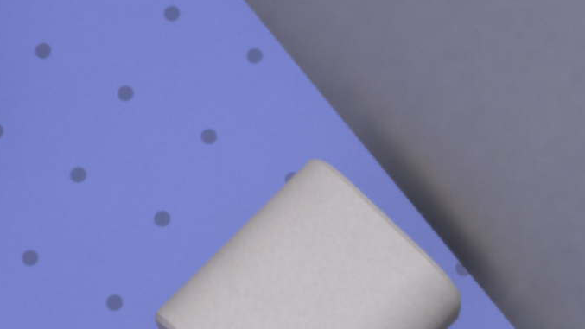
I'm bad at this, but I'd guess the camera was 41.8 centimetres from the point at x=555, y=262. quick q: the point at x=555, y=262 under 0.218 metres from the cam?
No.
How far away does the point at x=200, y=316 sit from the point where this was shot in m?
0.355
